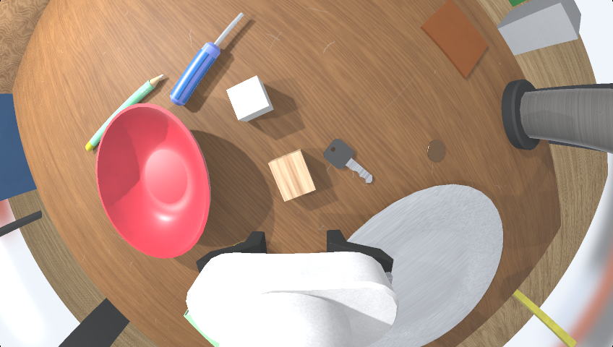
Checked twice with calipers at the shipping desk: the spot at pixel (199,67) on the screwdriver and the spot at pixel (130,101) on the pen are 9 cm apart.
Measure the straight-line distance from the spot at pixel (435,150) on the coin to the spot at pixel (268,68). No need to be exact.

Straight line: 17 cm.

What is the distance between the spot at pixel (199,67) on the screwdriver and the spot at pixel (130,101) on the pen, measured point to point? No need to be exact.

9 cm, going by the figure you gave.

